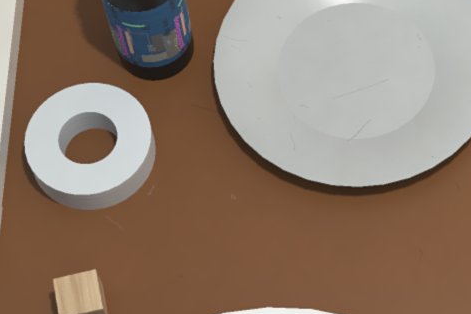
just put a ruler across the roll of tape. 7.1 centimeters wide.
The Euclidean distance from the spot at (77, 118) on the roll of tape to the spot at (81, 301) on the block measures 11.7 centimeters.
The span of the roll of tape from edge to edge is 7.1 centimeters.
